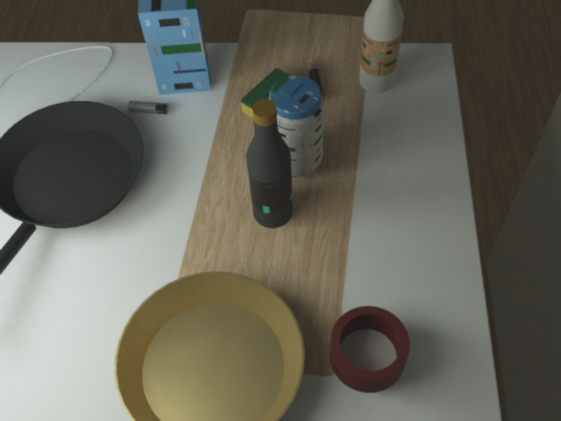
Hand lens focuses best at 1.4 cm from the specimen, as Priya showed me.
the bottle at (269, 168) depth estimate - 89.9 cm
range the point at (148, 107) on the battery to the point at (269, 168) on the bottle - 33.5 cm
